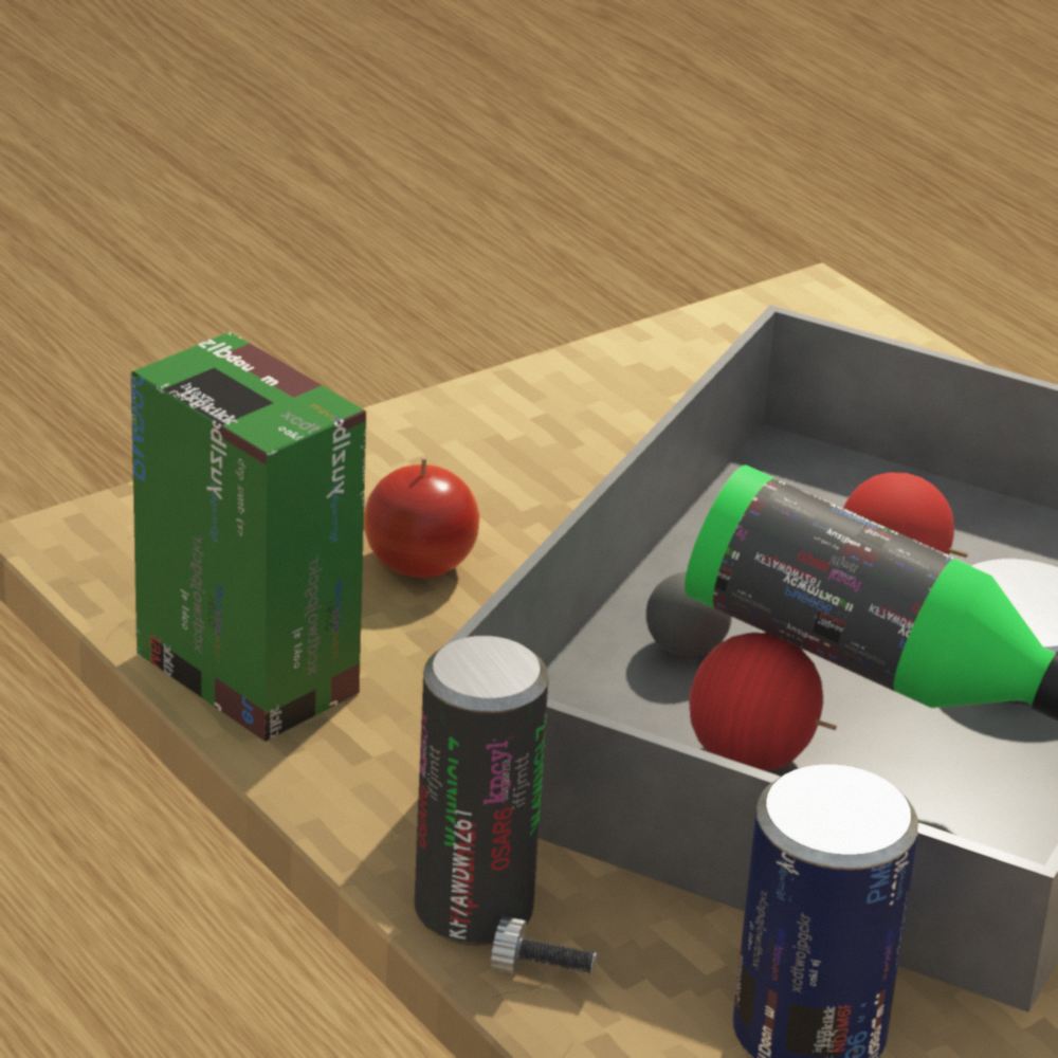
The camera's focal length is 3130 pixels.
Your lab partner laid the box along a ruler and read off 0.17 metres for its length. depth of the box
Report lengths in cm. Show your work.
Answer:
True span = 17.0 cm (given)
Edge pixels: (247, 341), (255, 734)
Apparent span = √((255 − 247)² + (734 − 341)²) = 393 px
Depth = focal length × true span / apparent span = 3130 × 17.0 / 393 = 135.4 cm
